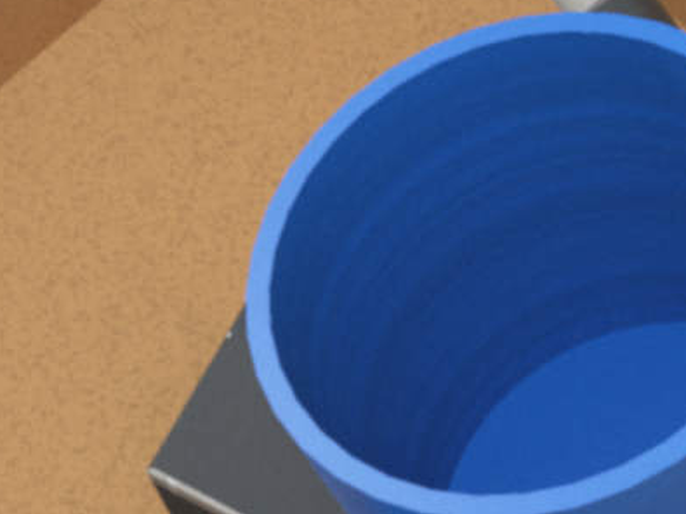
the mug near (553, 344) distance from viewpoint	38.5 centimetres
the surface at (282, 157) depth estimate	49.3 centimetres
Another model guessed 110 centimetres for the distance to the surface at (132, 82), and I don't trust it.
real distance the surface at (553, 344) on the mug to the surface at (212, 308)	11.4 centimetres
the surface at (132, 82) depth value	50.1 centimetres
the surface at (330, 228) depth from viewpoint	33.4 centimetres
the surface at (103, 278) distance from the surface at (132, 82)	4 centimetres
